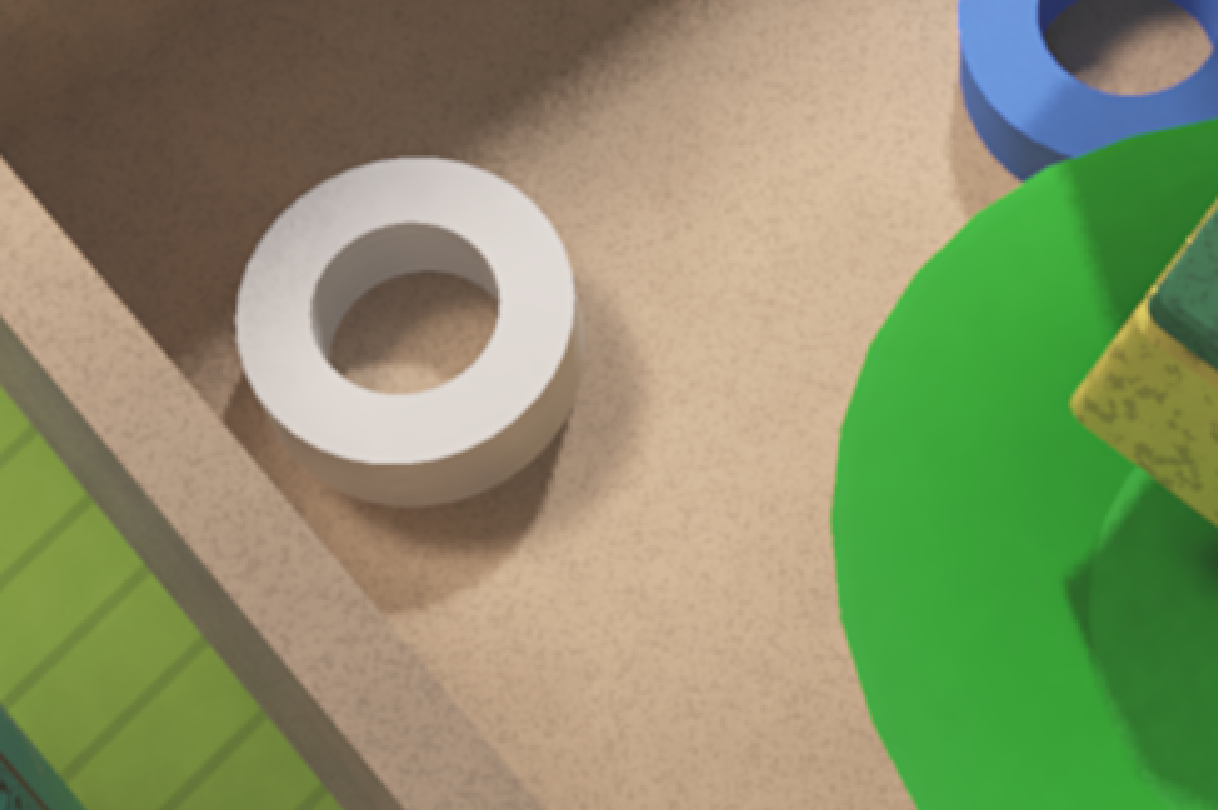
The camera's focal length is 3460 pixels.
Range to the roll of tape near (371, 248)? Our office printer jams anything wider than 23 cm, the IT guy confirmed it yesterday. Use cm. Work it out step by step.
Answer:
Actual size ~ 5.6 cm
Edge pixels: (263, 407), (565, 256)
Apparent size = sqrt((565 - 263)**2 + (407 - 256)**2) = 338 px
Depth = focal length * actual size / apparent size = 3460 * 5.6 / 338 = 57.3 cm
